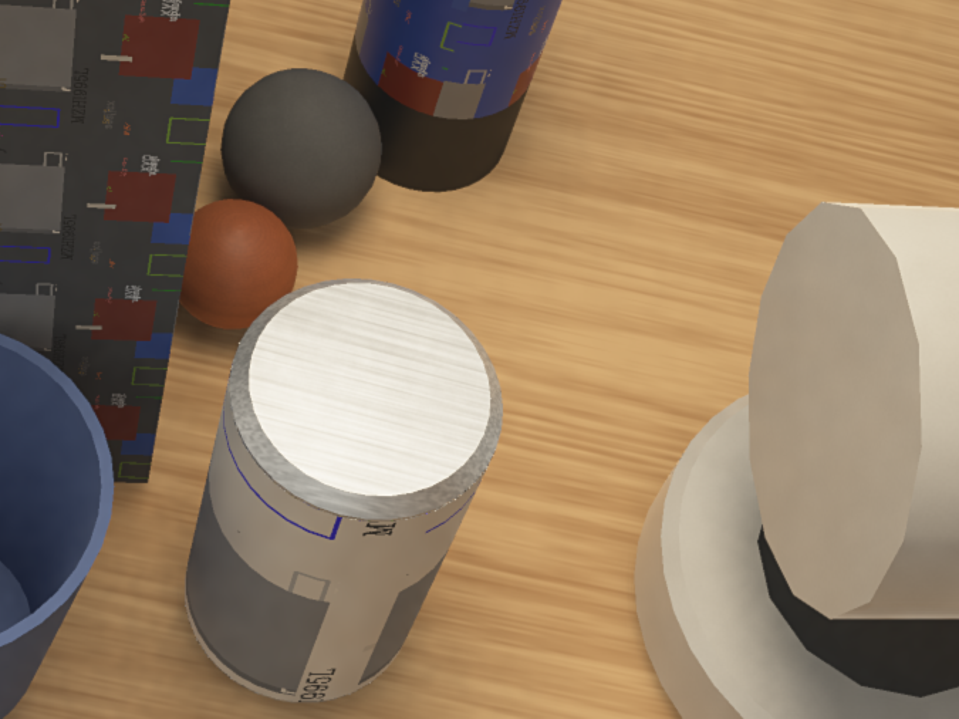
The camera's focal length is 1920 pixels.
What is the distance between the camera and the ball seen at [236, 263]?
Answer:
57 centimetres
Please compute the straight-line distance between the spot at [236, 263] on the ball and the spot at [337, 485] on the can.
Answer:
14.5 centimetres
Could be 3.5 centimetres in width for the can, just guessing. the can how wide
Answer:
6.4 centimetres
